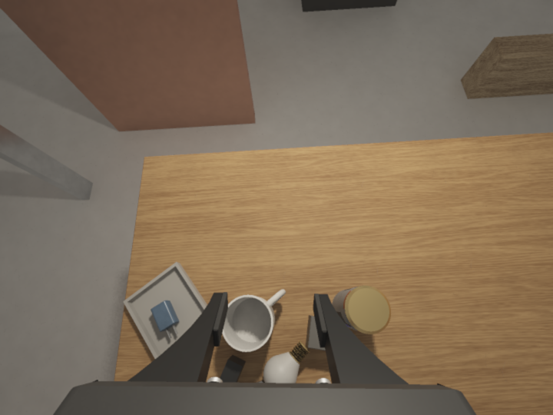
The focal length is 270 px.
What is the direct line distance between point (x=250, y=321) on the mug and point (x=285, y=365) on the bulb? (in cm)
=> 9.9 cm
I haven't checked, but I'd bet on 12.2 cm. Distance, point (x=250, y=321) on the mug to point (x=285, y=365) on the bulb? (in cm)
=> 9.9 cm
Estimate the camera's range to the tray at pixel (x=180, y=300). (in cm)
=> 50.5 cm
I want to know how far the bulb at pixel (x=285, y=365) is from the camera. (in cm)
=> 42.4 cm
